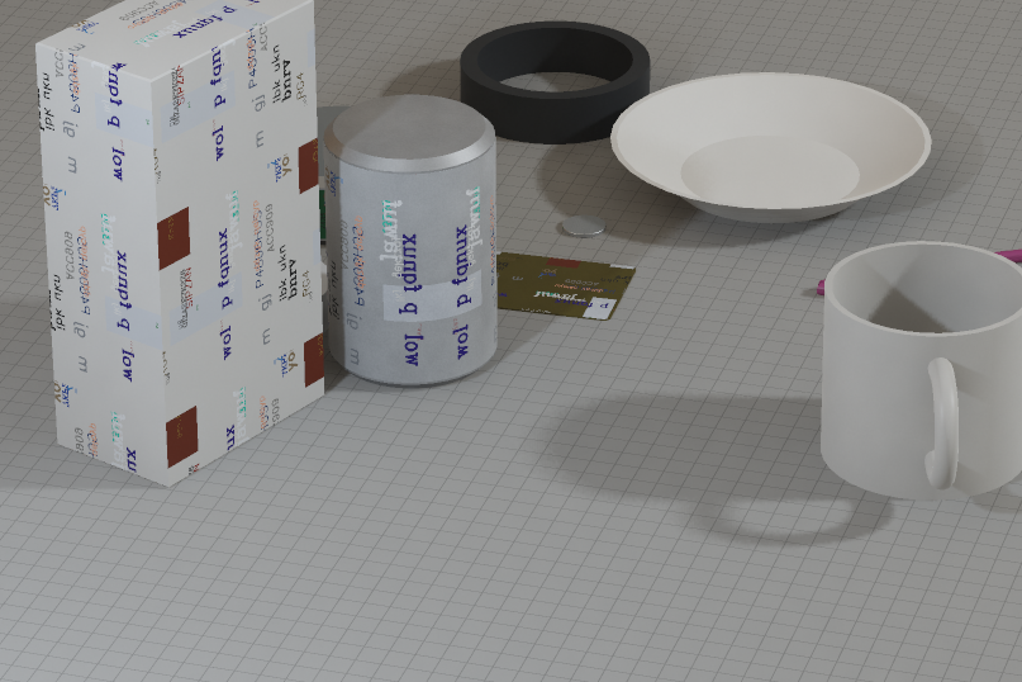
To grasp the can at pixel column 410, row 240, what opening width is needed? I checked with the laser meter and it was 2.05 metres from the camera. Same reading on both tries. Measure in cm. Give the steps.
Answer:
Distance ≈ 205.0 cm (from the question)
Edges: (327, 243), (495, 239)
Size in pixels = sqrt((495 - 327)^2 + (243 - 239)^2) = 168 px
Focal length ≈ 4850 px
Real size = distance * size in pixels / focal length = 205.0 * 168 / 4850 = 7.1 cm
